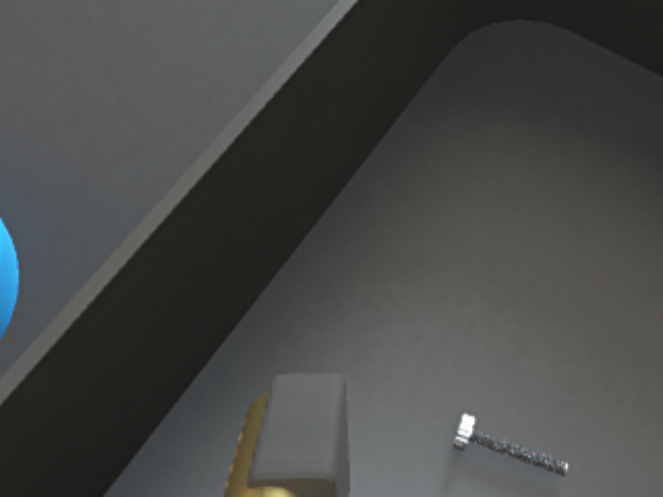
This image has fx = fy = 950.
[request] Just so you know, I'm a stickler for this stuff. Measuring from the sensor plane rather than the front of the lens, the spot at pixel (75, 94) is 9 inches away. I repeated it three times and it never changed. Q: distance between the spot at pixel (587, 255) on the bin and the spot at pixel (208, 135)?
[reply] approx. 4 inches
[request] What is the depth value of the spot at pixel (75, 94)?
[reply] 9 inches
